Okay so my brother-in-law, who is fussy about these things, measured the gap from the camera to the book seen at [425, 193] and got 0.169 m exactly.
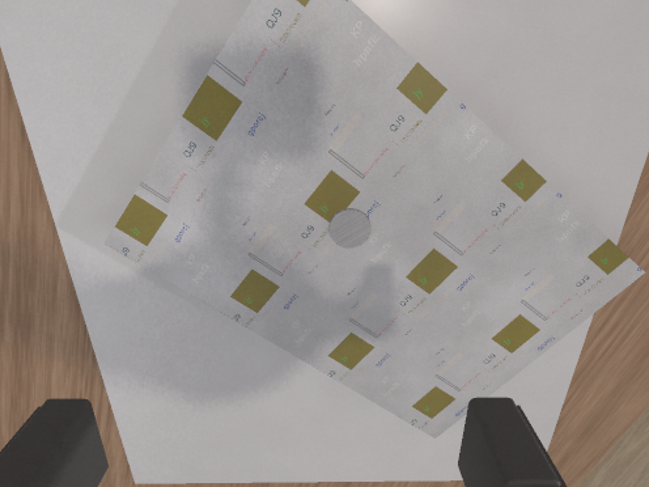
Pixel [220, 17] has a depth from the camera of 0.151 m.
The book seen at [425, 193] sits 0.169 m from the camera.
